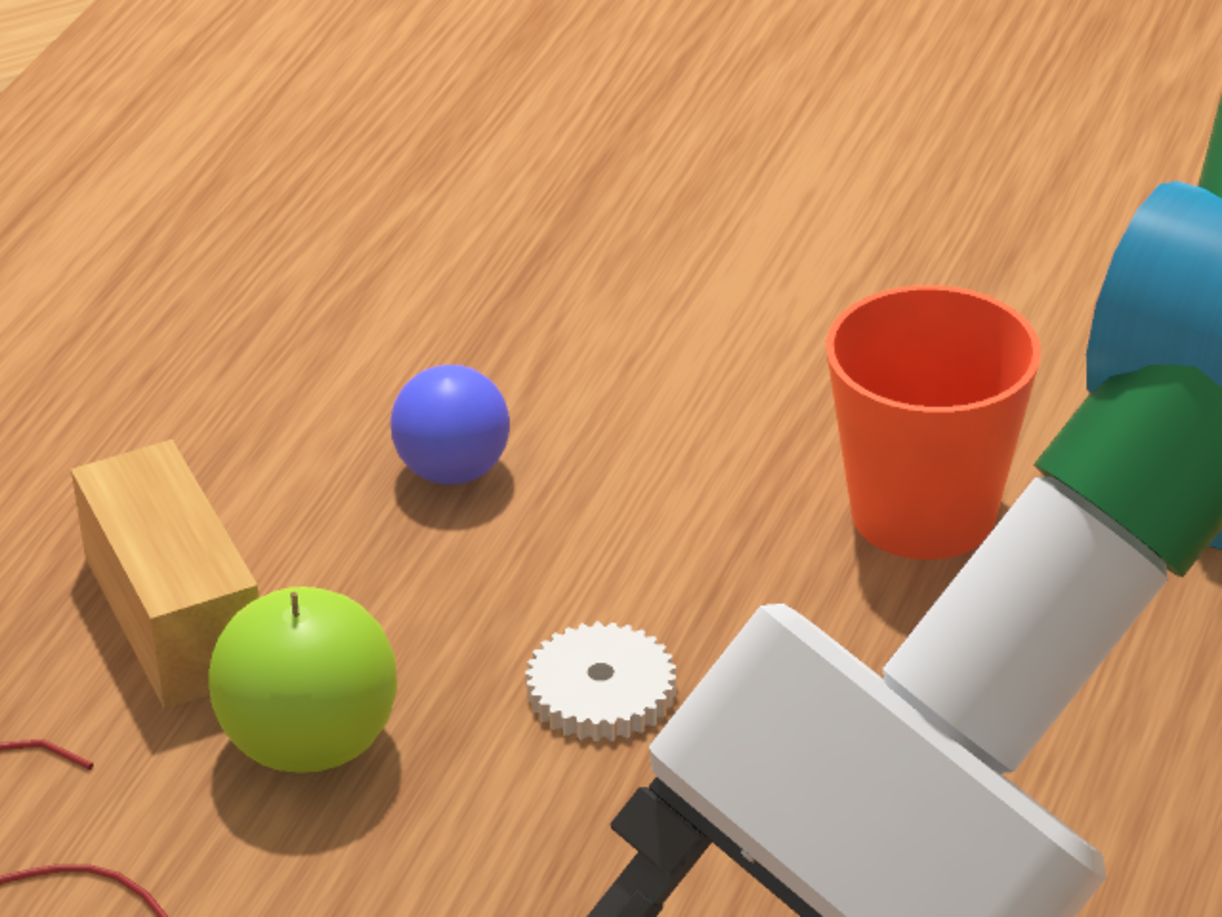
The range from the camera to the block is 118cm.
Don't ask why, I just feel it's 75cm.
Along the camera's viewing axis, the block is 118cm out.
